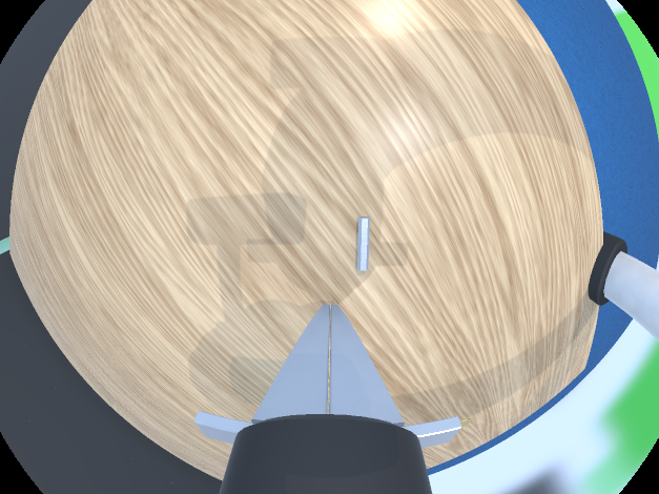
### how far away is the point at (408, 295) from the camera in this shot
The point at (408, 295) sits about 15.9 centimeters away.

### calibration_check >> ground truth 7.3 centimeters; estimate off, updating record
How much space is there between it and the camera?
7.3 centimeters from the camera.

